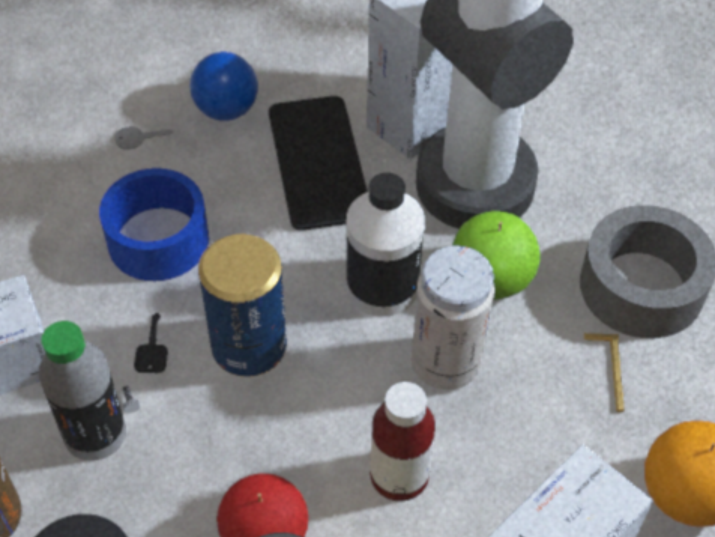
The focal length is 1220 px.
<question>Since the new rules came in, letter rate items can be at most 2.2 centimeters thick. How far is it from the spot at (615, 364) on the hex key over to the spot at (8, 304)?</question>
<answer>51.4 centimeters</answer>
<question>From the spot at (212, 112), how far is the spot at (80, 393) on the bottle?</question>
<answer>37.1 centimeters</answer>
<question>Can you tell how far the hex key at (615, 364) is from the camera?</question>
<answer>104.6 centimeters</answer>
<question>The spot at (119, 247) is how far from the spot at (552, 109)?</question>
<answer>45.9 centimeters</answer>
